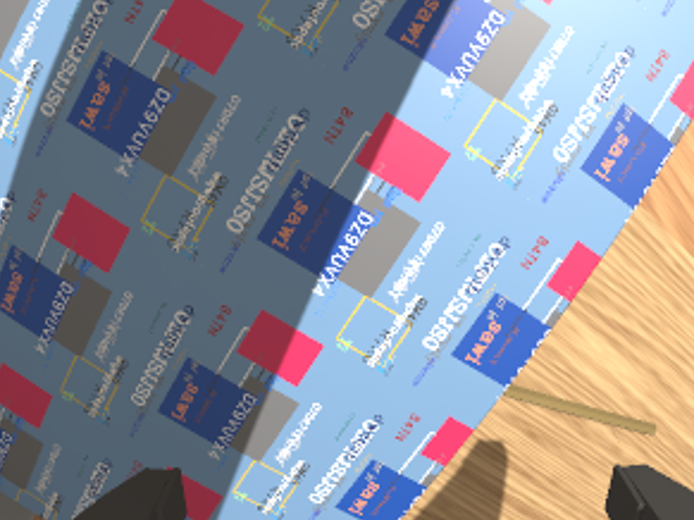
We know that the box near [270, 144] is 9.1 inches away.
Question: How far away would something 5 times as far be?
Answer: 45.5 inches

